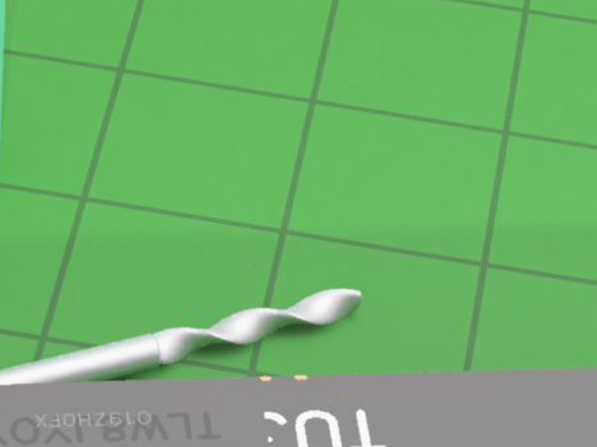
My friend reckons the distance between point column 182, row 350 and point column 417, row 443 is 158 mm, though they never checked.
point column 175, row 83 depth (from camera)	685 mm.
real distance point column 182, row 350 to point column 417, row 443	72 mm.
